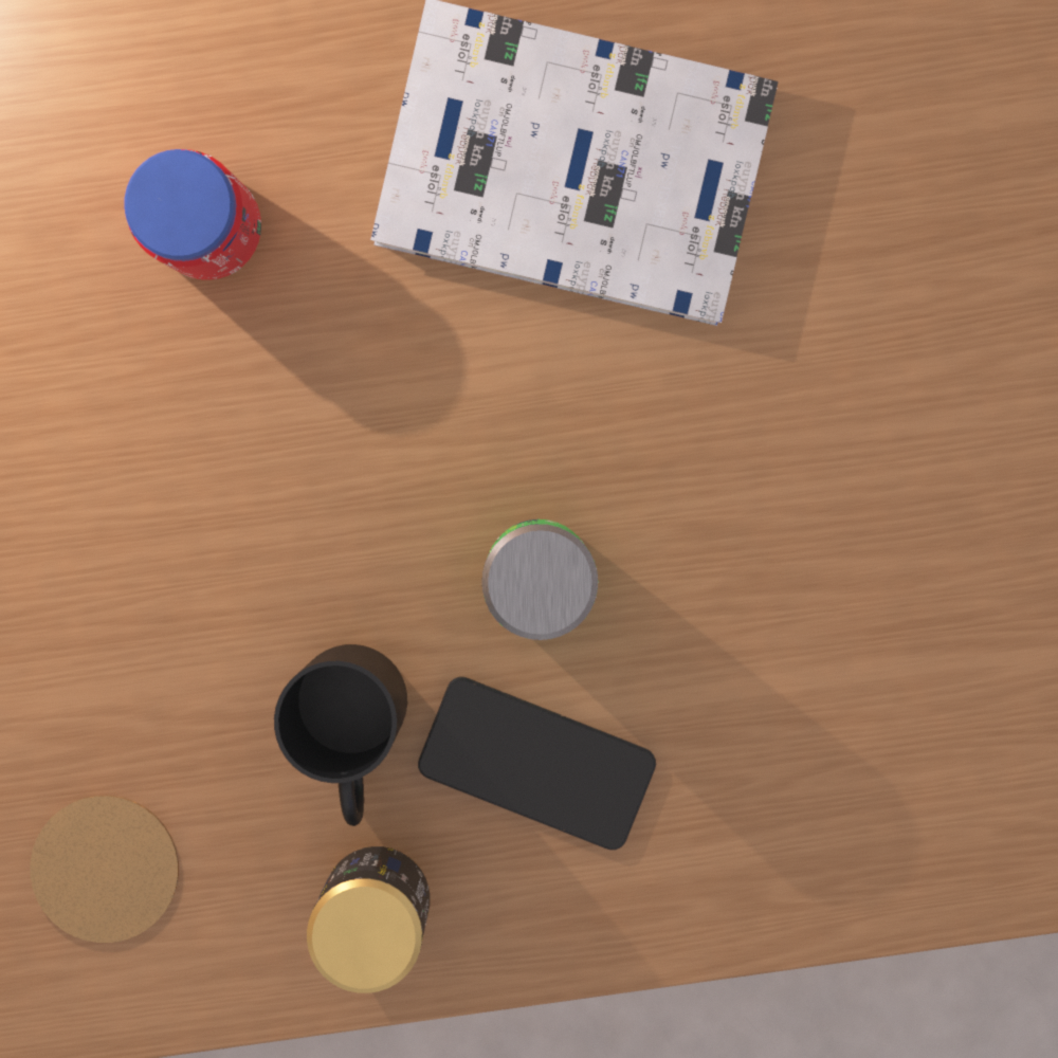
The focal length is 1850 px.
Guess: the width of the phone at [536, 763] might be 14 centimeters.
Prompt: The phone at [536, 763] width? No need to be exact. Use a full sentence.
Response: Edge to edge, the phone at [536, 763] spans 7 centimeters.

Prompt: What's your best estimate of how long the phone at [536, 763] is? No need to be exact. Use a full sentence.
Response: The longest visible dimension of the phone at [536, 763] is 15 centimeters.

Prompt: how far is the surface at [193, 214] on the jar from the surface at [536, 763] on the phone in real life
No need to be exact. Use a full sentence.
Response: Taking depth into account, the surface at [536, 763] on the phone and the surface at [193, 214] on the jar are 44 centimeters apart.

